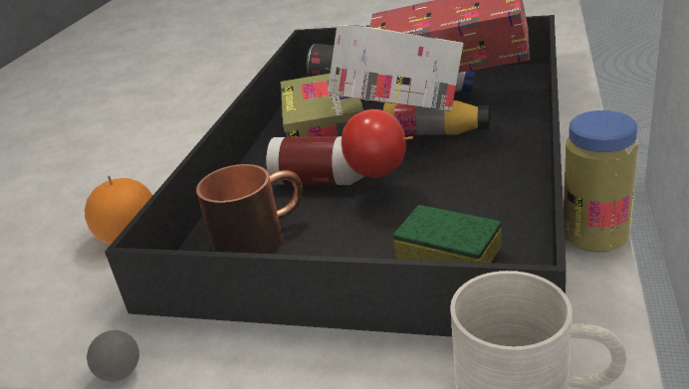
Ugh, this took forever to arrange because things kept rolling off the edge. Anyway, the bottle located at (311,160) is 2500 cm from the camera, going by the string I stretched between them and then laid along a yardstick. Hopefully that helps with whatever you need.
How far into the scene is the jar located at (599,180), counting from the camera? 60.8 cm
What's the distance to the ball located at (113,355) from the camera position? 56.7 cm
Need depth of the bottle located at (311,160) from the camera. 2500 cm can't be right. It looks like about 78.8 cm.
